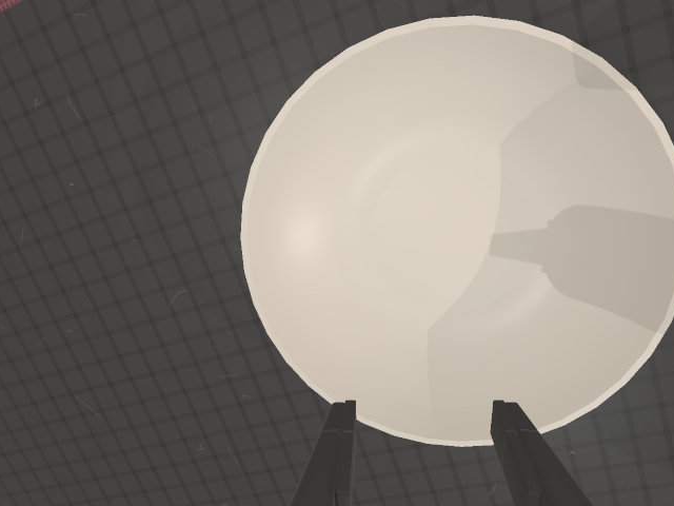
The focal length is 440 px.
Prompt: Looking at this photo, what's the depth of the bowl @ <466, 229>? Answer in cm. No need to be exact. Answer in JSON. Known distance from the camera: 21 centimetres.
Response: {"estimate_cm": 21}

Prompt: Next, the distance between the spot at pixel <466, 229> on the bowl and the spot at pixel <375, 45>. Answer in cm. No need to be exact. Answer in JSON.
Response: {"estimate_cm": 9}

